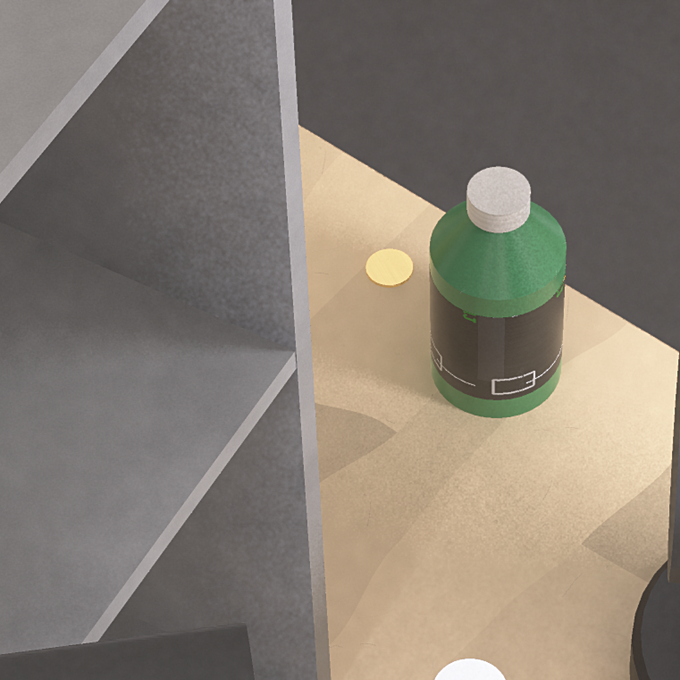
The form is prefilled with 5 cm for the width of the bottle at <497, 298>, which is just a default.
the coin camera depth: 166 cm.
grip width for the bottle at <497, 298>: 6 cm.
